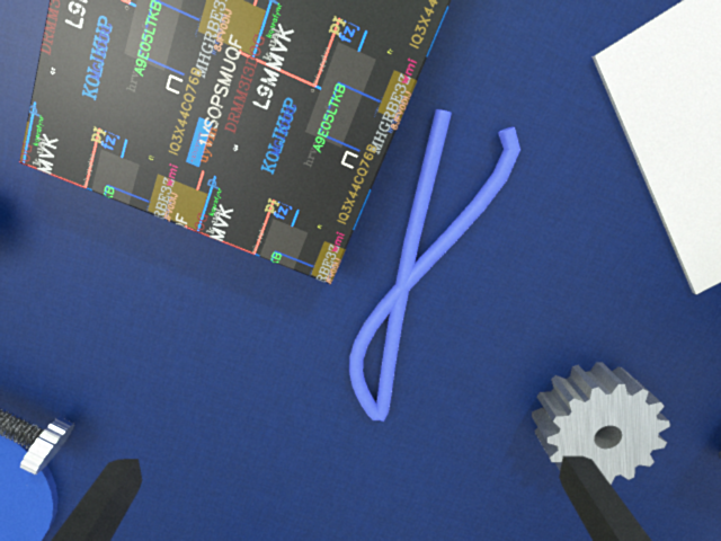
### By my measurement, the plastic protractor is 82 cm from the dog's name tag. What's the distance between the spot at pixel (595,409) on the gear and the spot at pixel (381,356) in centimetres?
approx. 9.4 cm

